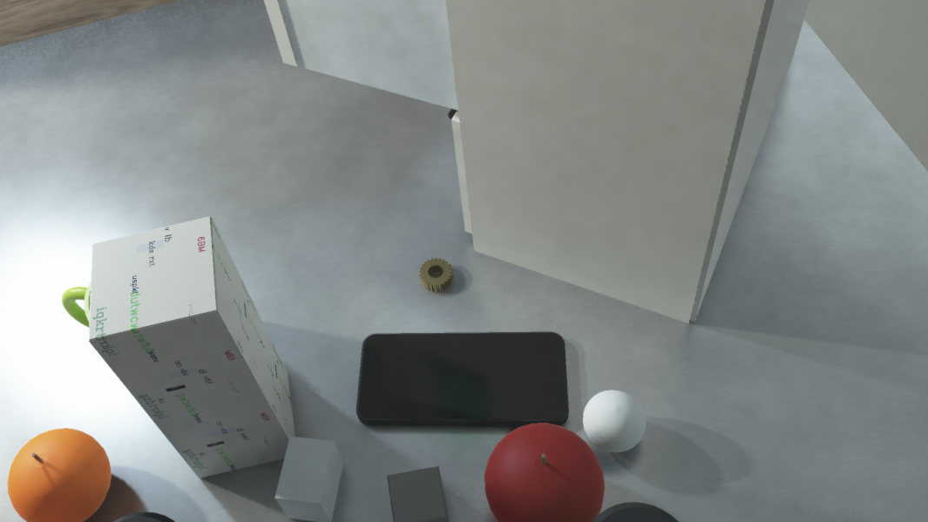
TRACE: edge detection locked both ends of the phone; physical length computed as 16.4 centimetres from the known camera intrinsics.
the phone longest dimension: 16.4 centimetres
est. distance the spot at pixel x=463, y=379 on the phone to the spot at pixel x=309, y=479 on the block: 14.7 centimetres
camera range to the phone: 71.2 centimetres
